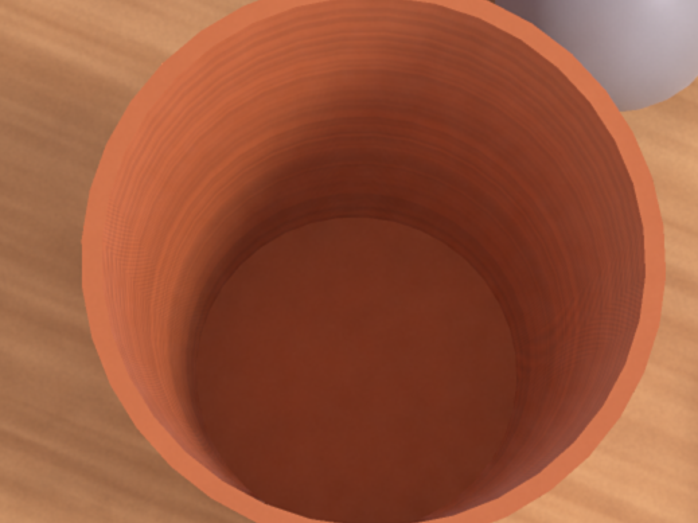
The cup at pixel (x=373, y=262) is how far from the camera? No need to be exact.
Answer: 64 cm
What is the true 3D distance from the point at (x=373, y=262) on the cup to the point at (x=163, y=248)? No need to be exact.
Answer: 6 cm
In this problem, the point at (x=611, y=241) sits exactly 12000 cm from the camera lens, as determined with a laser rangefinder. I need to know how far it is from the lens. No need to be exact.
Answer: About 58 cm, going by the photo. Is 12000 cm a typo?
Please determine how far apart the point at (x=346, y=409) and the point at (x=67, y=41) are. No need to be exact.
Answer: 8 cm
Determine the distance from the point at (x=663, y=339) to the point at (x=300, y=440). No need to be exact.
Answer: 7 cm
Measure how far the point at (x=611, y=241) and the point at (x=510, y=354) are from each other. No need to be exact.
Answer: 7 cm
